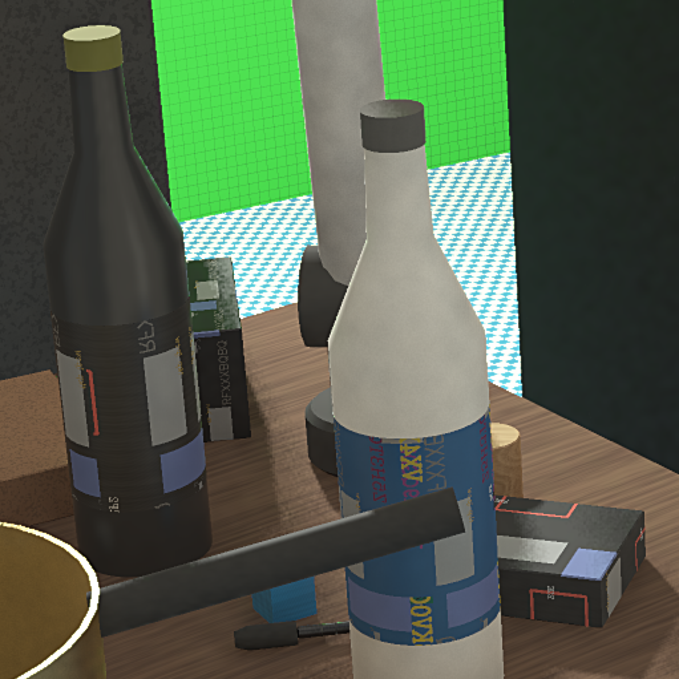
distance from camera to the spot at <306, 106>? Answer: Around 56.7 inches.
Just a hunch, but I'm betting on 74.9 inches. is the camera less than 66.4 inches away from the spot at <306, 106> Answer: Yes.
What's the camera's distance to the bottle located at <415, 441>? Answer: Around 47.3 inches.
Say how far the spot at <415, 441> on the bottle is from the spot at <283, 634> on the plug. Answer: Around 6.9 inches.
